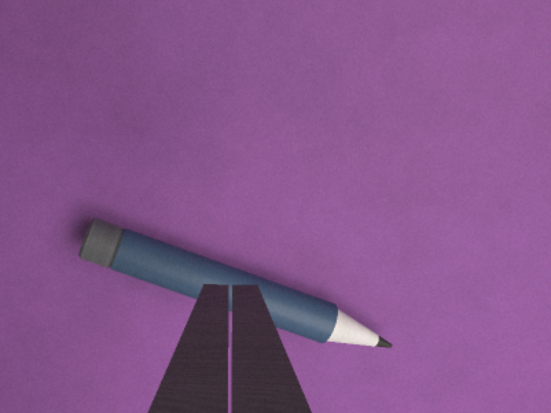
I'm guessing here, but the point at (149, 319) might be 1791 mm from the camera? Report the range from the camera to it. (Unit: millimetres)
243 mm
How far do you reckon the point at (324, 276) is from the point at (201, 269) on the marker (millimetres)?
45 mm
